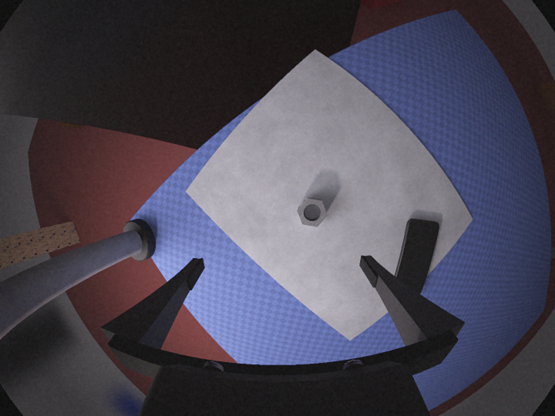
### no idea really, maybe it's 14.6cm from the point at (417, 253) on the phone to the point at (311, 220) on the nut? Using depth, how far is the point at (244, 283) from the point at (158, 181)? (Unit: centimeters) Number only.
141.1

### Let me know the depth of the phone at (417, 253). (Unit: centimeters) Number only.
28.1

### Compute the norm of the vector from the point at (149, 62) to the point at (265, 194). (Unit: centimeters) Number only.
45.4

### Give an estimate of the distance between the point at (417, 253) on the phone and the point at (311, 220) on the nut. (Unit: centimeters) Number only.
19.4

